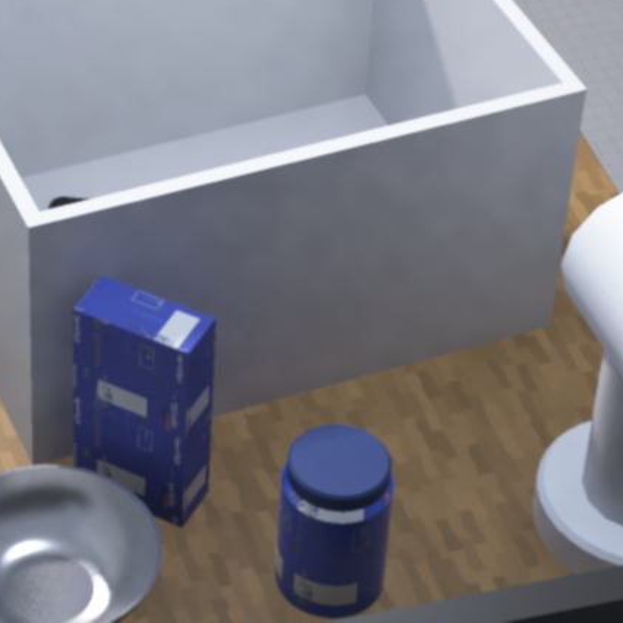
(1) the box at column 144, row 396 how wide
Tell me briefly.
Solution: roughly 0.09 metres
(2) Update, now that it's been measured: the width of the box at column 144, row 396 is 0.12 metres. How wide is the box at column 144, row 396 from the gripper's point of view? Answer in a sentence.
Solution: I'll go with the given 0.12 metres.
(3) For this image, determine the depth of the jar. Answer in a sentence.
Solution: The depth is 2.18 metres.
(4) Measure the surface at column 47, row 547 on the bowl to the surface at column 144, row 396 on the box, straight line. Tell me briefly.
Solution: Straight line: 0.17 metres.
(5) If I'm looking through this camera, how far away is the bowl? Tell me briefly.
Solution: 2.33 metres from the camera.
